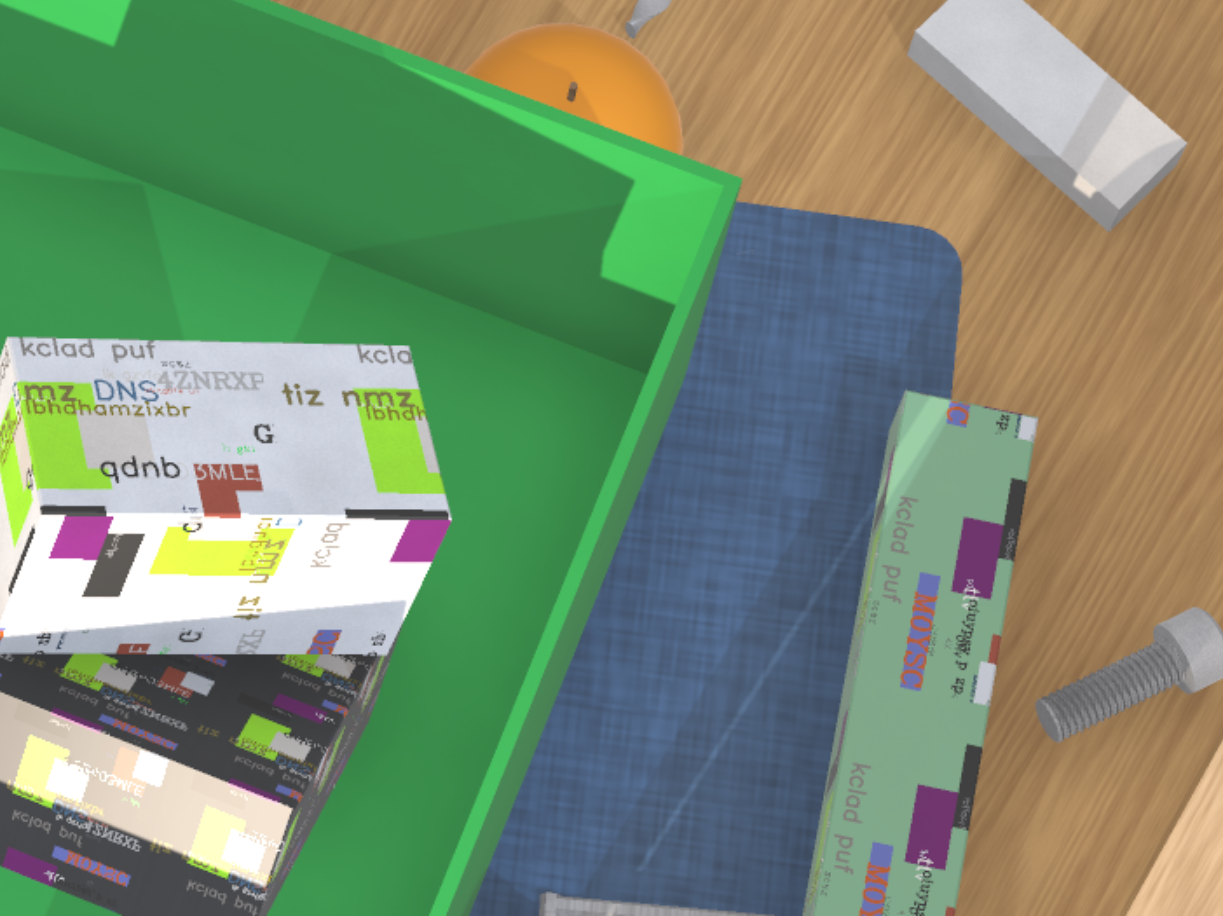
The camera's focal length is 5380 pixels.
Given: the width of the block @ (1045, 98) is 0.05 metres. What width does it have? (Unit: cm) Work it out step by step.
Real size ~ 5.0 cm (given)
Answer: 5.0 cm
